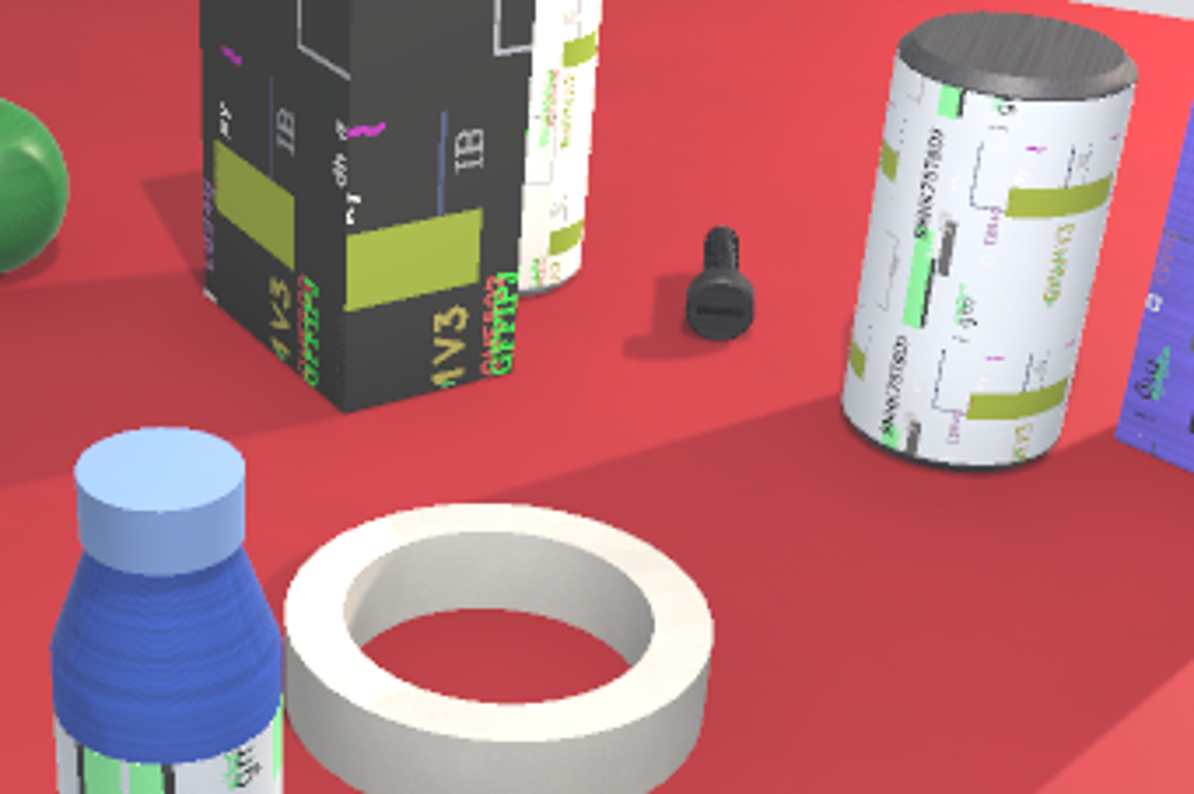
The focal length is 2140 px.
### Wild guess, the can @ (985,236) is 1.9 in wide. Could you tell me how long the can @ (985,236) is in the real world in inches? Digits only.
5.2

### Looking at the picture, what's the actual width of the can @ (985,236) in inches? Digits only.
2.5

